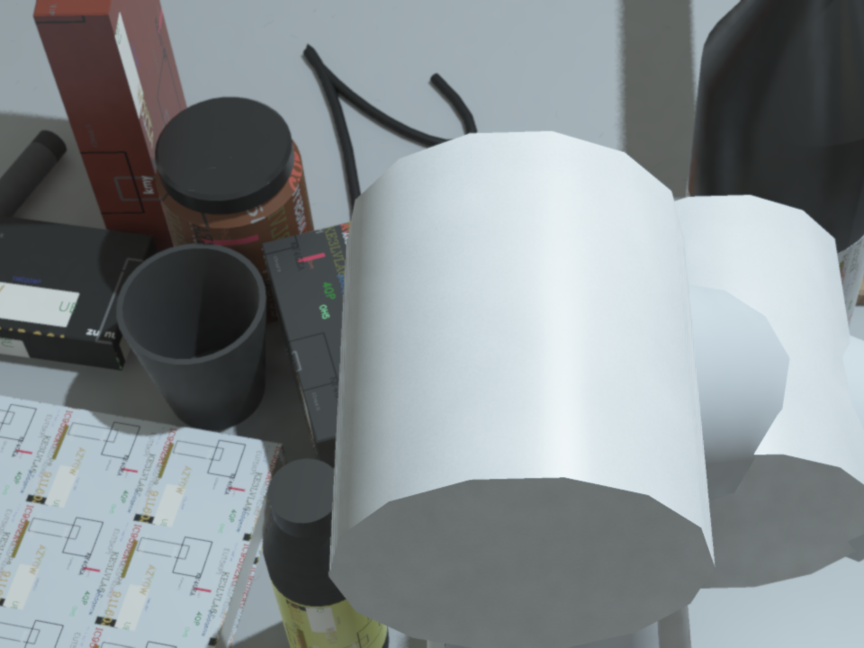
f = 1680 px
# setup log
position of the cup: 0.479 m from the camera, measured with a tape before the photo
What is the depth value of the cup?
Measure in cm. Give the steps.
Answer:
Depth = 47.9 cm (given)
Answer: 47.9 cm
